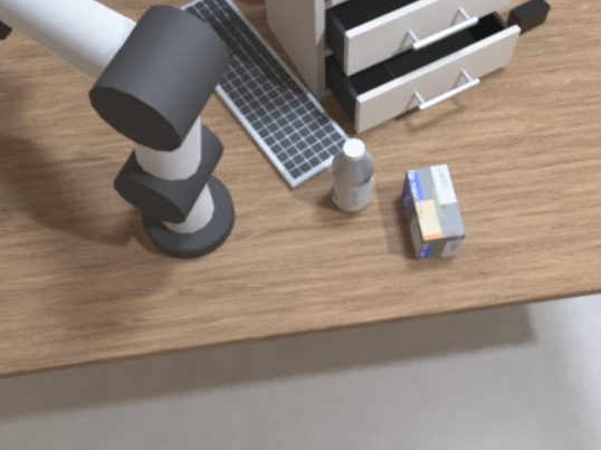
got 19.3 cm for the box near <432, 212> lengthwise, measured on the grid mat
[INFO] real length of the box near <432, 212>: 19.3 cm.
